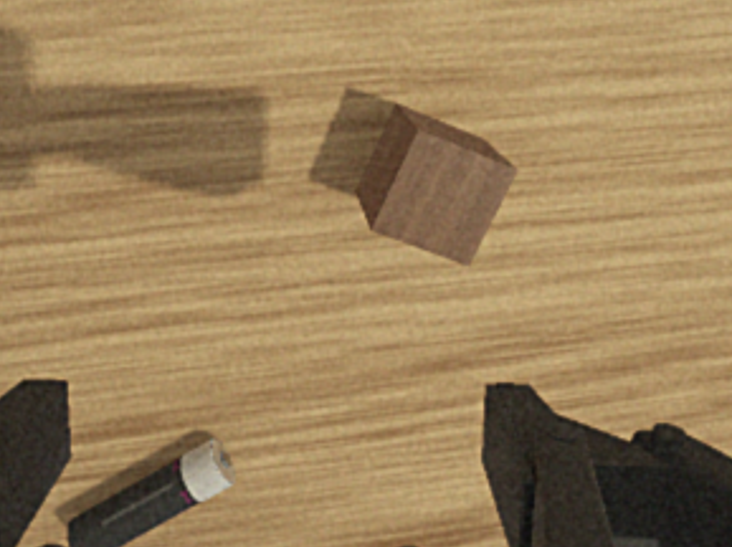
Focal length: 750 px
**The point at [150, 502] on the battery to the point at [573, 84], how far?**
Roughly 171 millimetres

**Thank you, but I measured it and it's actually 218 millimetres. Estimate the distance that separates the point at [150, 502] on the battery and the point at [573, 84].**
218 millimetres

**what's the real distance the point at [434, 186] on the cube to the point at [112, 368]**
Roughly 141 millimetres

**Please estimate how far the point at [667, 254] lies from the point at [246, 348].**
Roughly 168 millimetres

